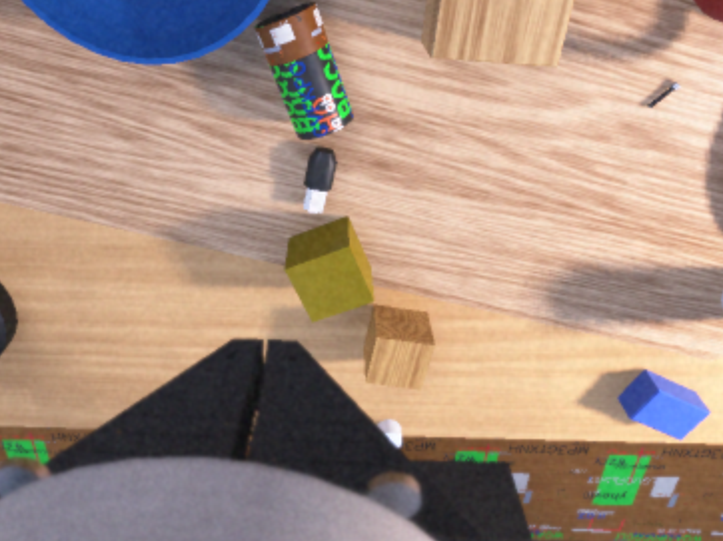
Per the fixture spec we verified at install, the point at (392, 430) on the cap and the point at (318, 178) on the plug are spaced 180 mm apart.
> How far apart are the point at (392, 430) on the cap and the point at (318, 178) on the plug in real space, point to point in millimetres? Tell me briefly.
Straight line: 180 mm.
